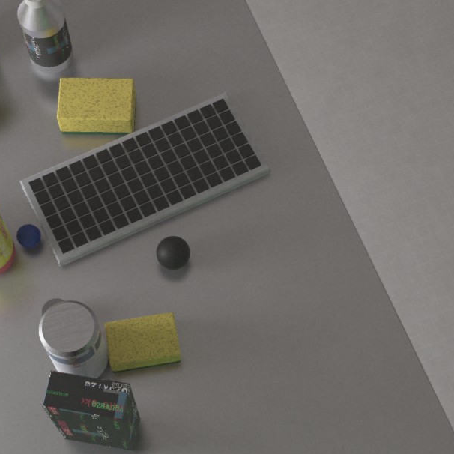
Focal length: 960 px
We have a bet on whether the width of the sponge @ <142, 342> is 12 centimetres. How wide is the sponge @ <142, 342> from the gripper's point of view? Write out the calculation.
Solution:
Depth ≈ 114.7 cm
Edges: (107, 348), (177, 336)
Size in pixels = √((177 − 107)² + (348 − 336)²) = 71 px
True size = depth × size in pixels ÷ focal length = 114.7 × 71 ÷ 960 = 8.5 cm
